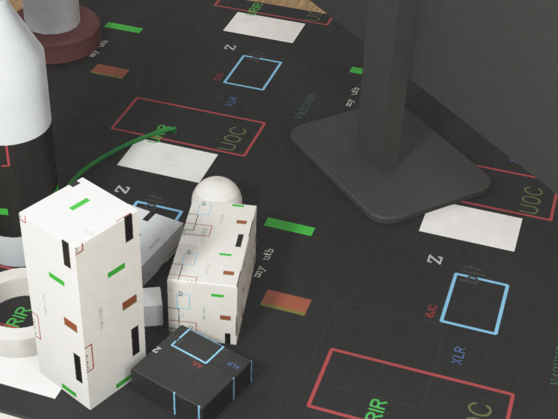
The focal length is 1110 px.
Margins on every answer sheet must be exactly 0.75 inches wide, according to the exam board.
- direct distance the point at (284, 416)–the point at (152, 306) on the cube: 7 inches
